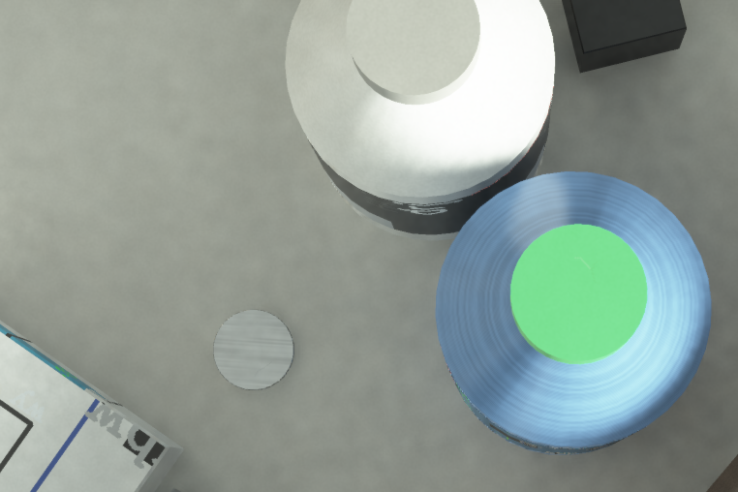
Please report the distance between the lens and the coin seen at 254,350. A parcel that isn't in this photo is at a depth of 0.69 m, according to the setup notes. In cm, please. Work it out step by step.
Actual size ~ 2.2 cm
Edge pixels: (213, 349), (293, 349)
Size in the image = 293 - 213 = 80 px
Focal length ~ 2330 px
Distance from the camera = focal length * actual size / size in the image = 2330 * 2.2 / 80 = 64.1 cm
